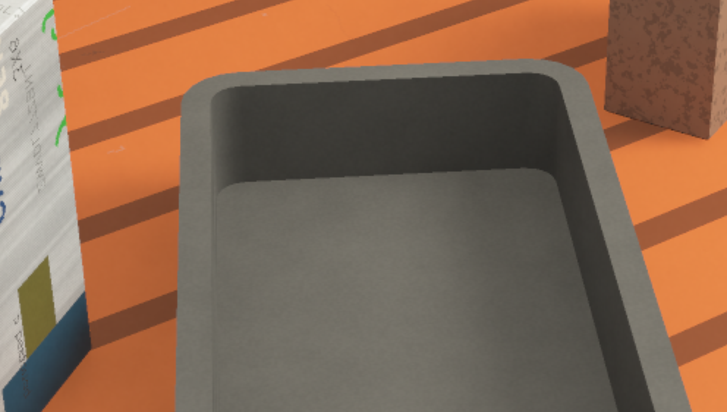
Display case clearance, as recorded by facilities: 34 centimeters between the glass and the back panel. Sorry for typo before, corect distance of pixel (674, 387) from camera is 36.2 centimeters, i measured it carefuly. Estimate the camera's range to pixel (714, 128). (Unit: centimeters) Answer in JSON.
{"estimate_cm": 48.6}
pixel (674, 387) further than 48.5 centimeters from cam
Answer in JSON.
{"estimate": false}
